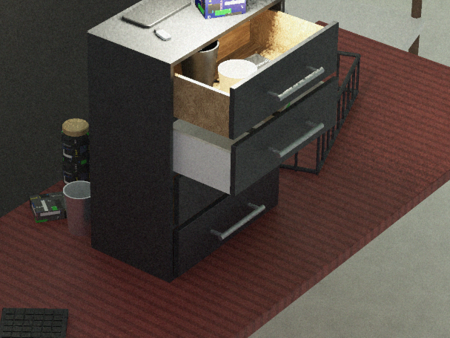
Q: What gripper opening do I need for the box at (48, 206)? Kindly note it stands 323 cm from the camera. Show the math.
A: Distance = 323.0 cm (from the question)
Edge pixels: (31, 209), (65, 204)
Span in the image = sqrt((65 - 31)^2 + (209 - 204)^2) = 34 px
Focal length ≈ 1950 px
Real span = distance * span in the image / focal length = 323.0 * 34 / 1950 = 5.6 cm
